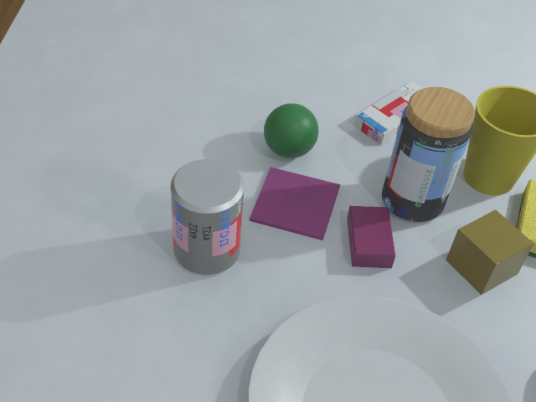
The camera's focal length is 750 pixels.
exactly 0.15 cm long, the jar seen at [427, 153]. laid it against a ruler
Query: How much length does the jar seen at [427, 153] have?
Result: Roughly 0.154 meters. The 0.15 cm figure must have the wrong number or unit.
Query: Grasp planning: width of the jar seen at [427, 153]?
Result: About 0.071 meters across.
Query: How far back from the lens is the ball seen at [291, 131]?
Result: Estimated at 0.881 meters.
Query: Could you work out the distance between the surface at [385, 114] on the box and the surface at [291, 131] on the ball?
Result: About 0.15 meters apart.
